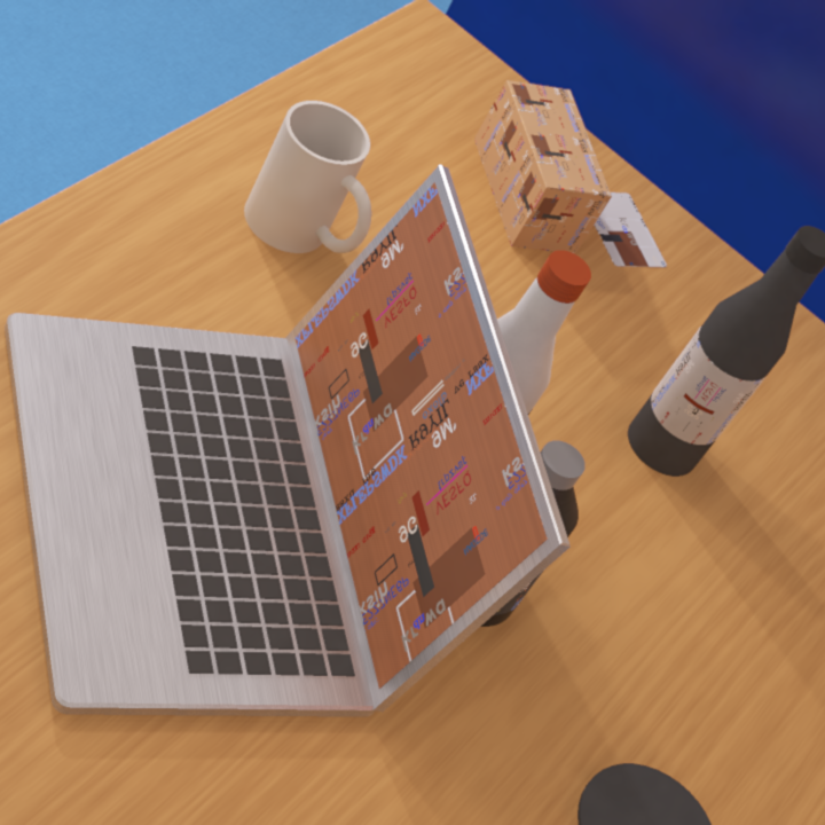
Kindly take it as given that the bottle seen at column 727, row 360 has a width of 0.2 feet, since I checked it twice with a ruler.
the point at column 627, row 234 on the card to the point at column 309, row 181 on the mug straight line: 1.2 feet
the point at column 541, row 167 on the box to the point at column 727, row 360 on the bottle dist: 0.9 feet
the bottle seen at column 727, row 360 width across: 0.2 feet
